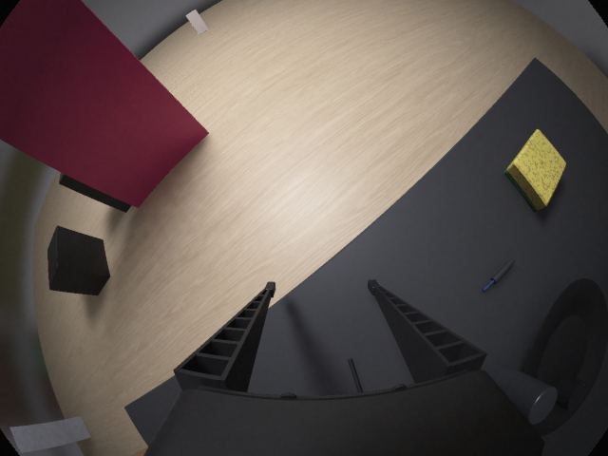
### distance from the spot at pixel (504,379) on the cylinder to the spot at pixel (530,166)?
0.193 meters.

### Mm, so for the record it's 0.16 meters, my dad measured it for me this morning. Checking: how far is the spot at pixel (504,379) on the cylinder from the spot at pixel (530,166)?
0.16 meters.

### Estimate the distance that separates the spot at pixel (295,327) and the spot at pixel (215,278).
0.683 meters.

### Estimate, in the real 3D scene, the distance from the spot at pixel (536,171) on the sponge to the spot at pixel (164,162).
1.182 meters.

